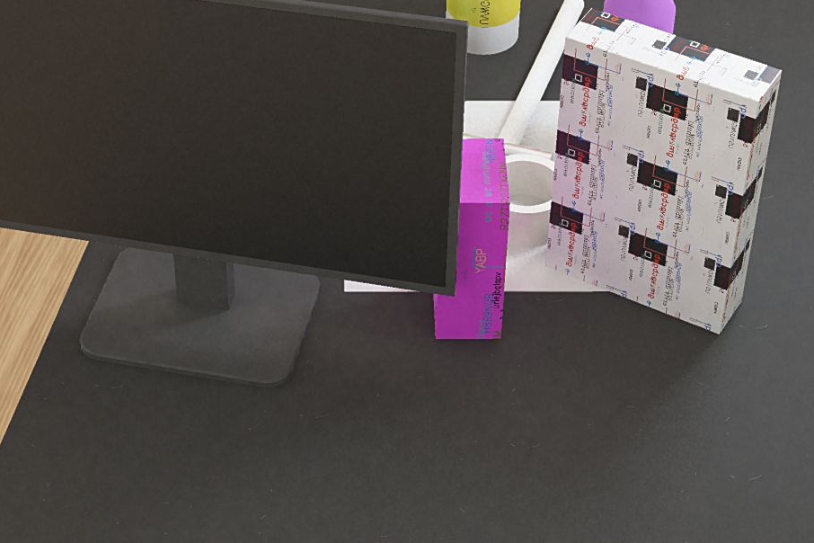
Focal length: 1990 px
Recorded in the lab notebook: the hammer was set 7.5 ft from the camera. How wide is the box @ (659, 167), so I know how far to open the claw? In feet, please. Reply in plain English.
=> 0.7 ft wide.
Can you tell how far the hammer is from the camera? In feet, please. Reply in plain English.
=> 7.5 ft from the camera.
